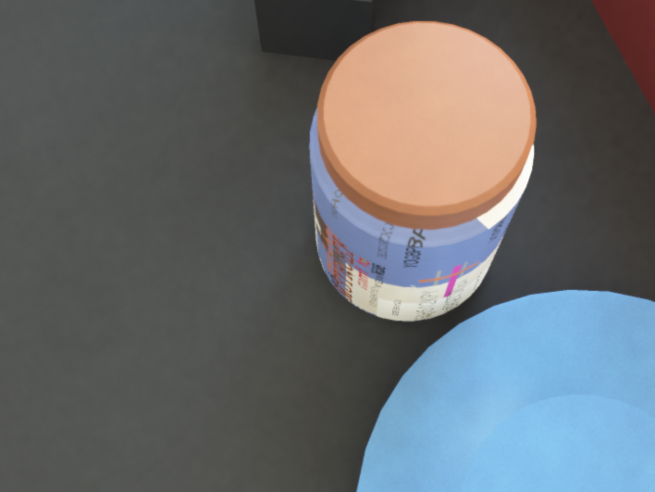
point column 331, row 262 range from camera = 335 millimeters
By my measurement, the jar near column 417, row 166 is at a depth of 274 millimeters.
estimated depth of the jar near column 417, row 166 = 274 millimeters
